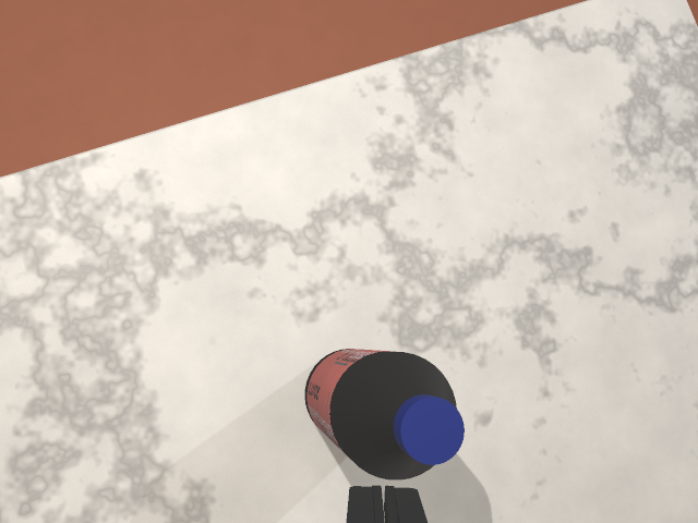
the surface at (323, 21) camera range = 147 centimetres
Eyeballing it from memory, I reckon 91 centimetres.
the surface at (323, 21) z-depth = 147 centimetres
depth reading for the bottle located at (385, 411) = 31 centimetres
